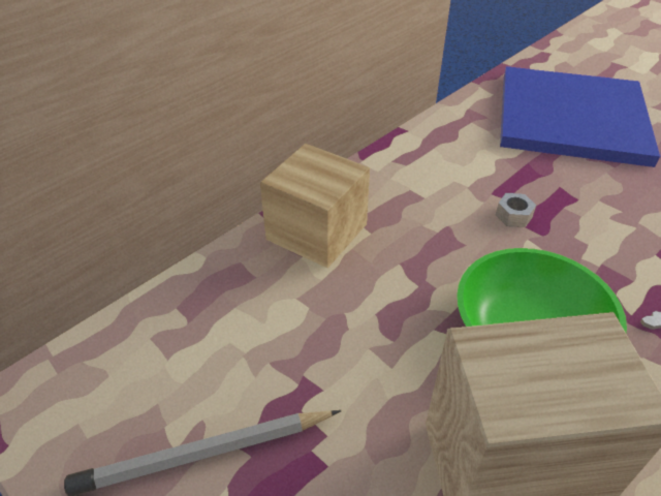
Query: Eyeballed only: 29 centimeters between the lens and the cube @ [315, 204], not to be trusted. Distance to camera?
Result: 29.7 centimeters
